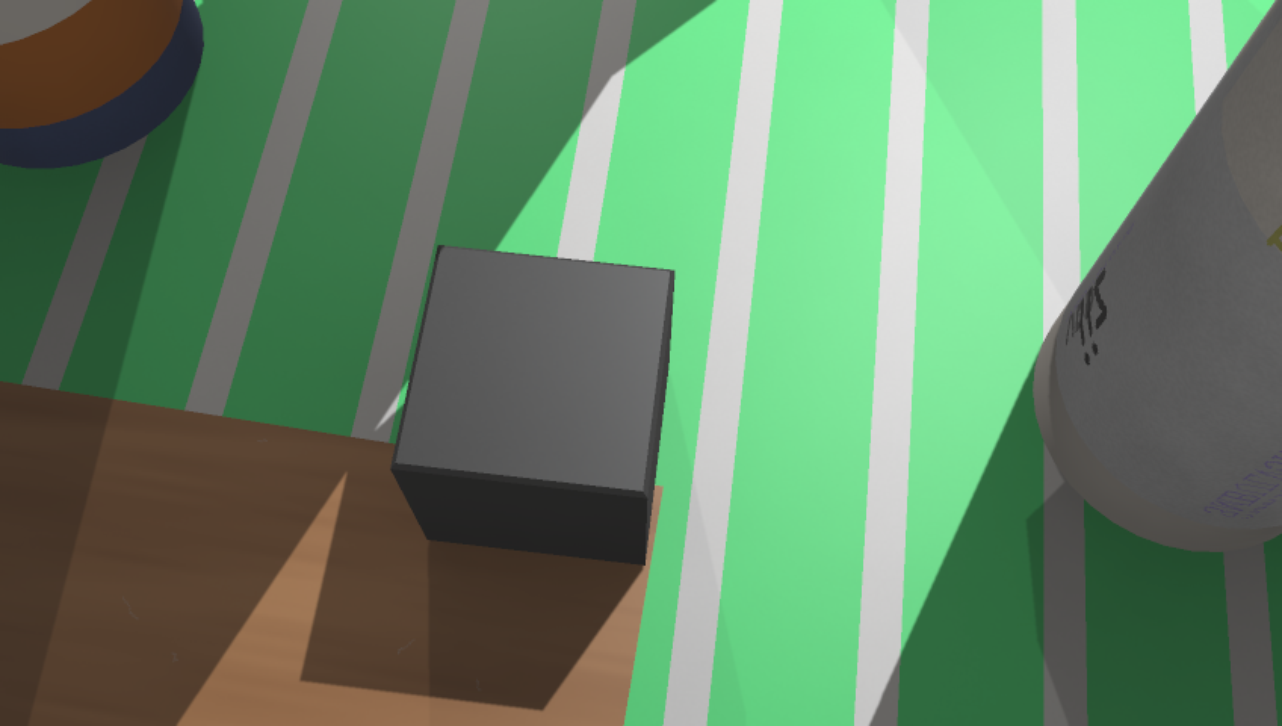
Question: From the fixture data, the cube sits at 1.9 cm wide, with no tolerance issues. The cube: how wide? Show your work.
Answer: Real span = 1.9 cm, as given
There's nothing to calculate: the width is 1.9 cm.
